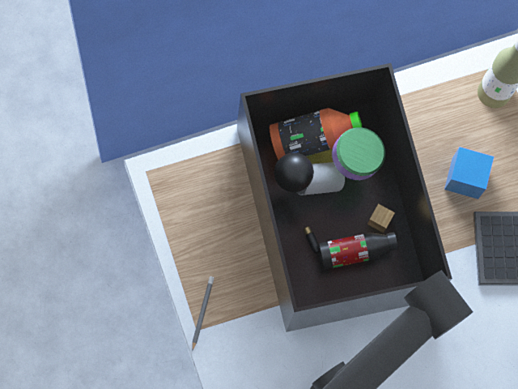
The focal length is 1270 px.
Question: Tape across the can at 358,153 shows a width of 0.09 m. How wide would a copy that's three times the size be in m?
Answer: 0.27 m.

